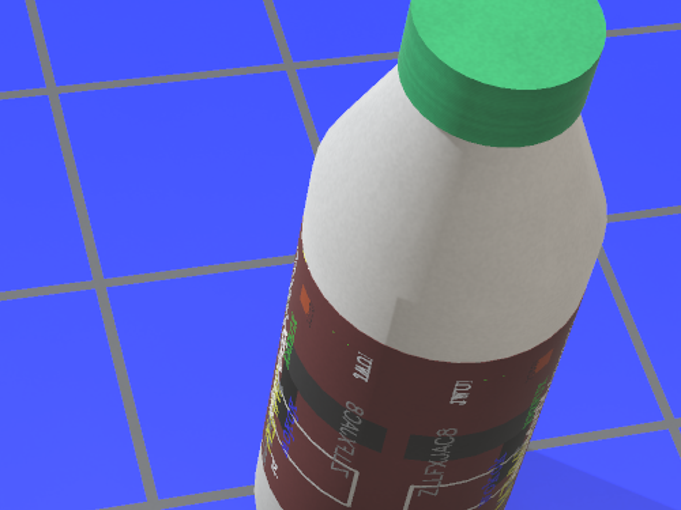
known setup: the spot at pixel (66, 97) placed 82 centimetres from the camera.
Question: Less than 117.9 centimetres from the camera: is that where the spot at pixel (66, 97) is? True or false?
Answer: True.

